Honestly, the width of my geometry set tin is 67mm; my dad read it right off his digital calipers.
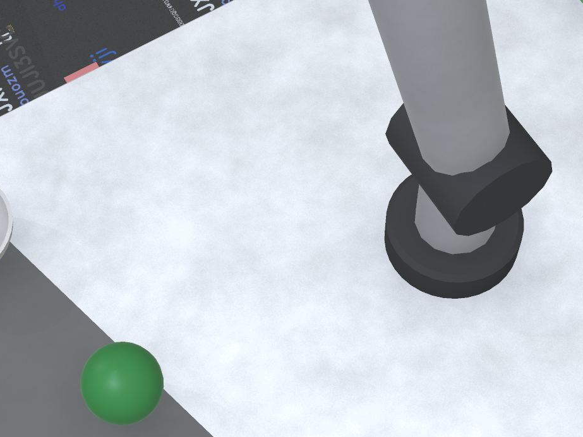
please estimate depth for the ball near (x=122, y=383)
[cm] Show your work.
Real span: about 5.5 cm
Edge pixels: (80, 383), (163, 383)
Span in pixels = 163 - 80 = 83 px
Focal length: about 1290 px
Depth = focal length * real span / span in pixels = 1290 * 5.5 / 83 = 85.5 cm
